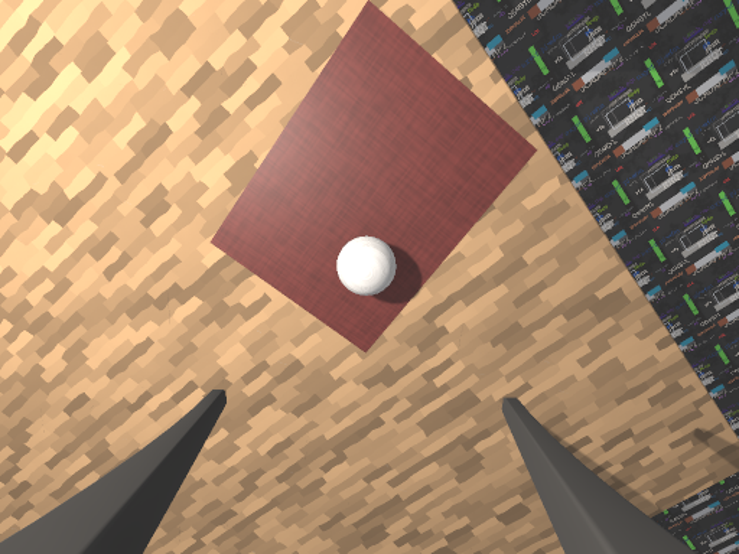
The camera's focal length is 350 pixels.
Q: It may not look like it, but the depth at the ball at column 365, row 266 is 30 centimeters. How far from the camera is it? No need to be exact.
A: 30 centimeters
